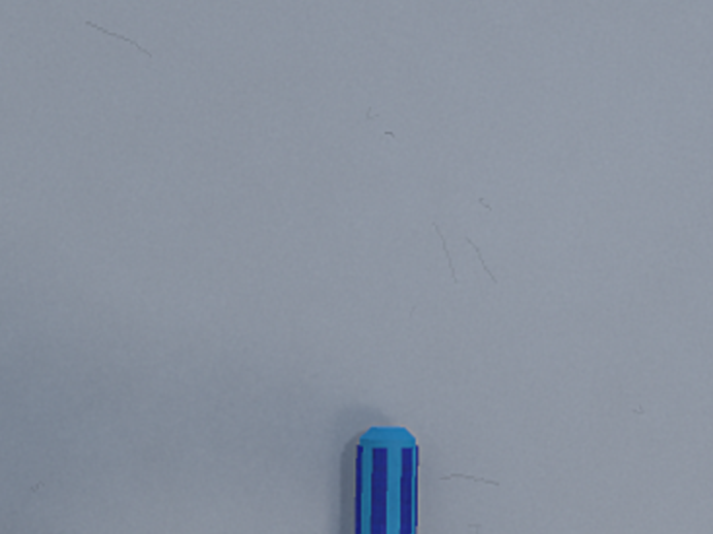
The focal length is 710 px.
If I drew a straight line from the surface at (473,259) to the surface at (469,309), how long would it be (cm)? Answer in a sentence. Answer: Between the surface at (473,259) and the surface at (469,309), the distance is 1.5 centimeters.
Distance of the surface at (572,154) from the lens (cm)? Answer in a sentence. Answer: The surface at (572,154) has a depth from the camera of 22 centimeters.
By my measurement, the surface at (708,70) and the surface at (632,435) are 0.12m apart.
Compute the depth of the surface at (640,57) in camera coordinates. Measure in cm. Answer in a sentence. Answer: Along the camera's viewing axis, the surface at (640,57) is 22.7 centimeters out.
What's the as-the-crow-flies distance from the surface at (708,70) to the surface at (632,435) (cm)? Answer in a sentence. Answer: The vector from the surface at (708,70) to the surface at (632,435) has a length of 12 centimeters.
